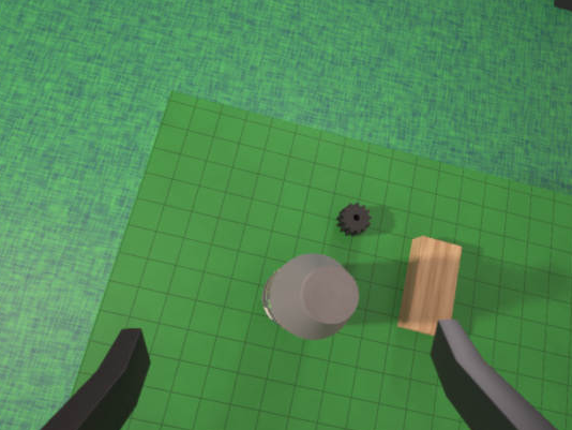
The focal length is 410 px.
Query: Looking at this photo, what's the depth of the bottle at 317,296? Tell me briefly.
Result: Roughly 0.216 m.
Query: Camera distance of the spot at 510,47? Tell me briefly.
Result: Depth: 1.437 m.
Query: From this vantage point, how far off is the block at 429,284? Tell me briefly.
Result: The block at 429,284 sits about 0.375 m away.
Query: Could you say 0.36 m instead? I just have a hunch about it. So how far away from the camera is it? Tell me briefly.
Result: About 0.375 m.
